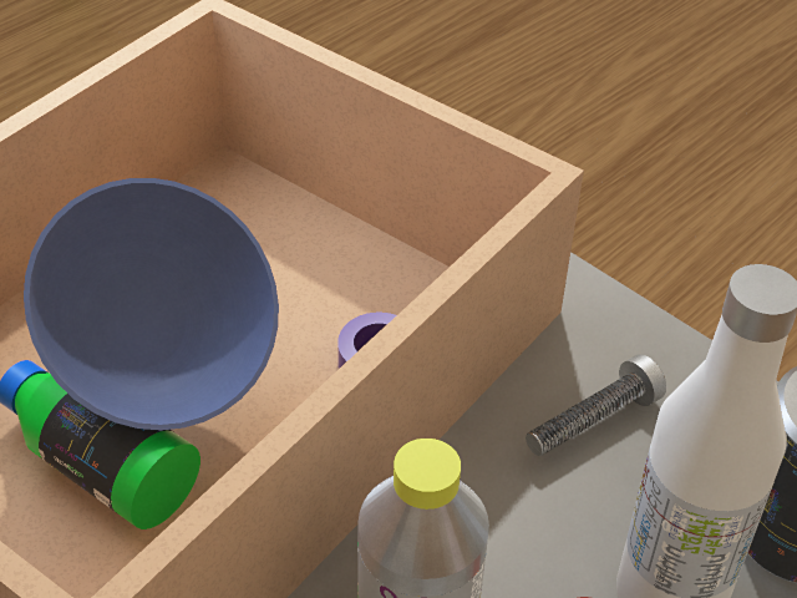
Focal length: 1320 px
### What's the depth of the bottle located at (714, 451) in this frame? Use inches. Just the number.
23.3

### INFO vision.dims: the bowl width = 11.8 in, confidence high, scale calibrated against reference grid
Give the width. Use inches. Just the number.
11.8

